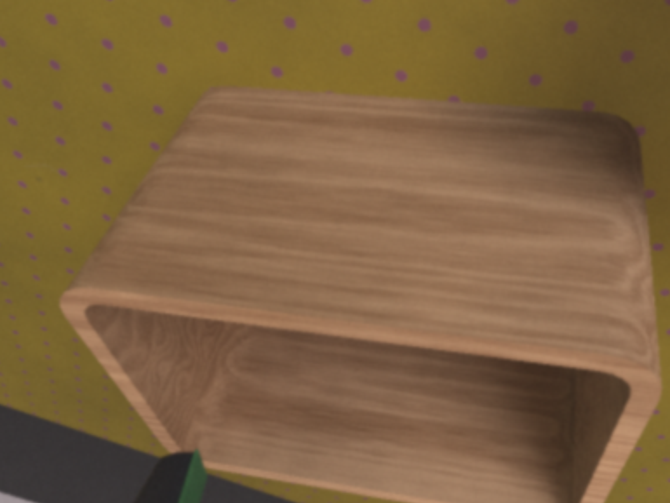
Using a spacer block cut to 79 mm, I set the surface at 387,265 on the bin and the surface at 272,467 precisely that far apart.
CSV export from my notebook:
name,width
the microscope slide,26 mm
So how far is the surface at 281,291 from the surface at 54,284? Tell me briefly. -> 168 mm
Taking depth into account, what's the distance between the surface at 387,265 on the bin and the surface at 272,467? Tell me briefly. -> I get 79 mm.
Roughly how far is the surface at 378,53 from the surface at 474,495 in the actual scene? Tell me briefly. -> It comes to 107 mm.
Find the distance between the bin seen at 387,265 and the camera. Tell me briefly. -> 109 mm from the camera.
